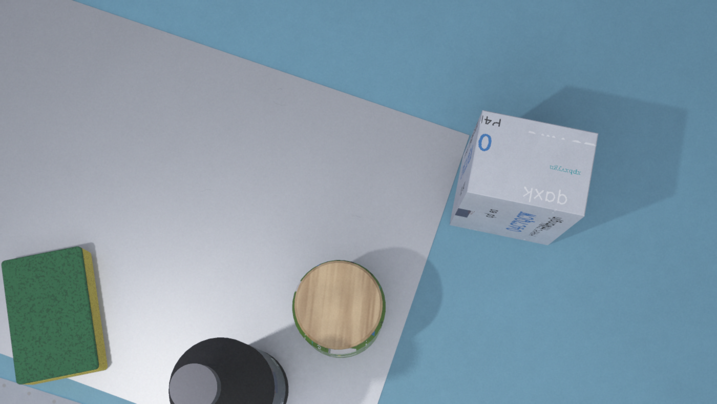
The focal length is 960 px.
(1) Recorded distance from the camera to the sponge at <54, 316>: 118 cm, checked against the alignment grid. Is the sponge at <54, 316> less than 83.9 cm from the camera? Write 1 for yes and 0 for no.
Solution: 0
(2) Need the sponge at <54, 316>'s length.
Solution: roughly 15.6 cm
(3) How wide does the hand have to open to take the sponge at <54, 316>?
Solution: roughly 10.7 cm
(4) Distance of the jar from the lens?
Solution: roughly 107.2 cm
